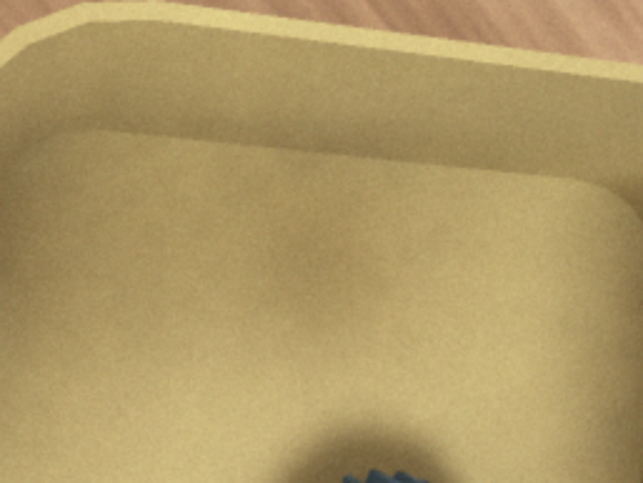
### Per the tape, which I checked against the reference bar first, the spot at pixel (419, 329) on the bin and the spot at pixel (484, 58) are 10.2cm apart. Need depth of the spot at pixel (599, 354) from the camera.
The camera is 23.1cm from the spot at pixel (599, 354).

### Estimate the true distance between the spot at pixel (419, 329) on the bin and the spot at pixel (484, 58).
You said it's 10.2cm.

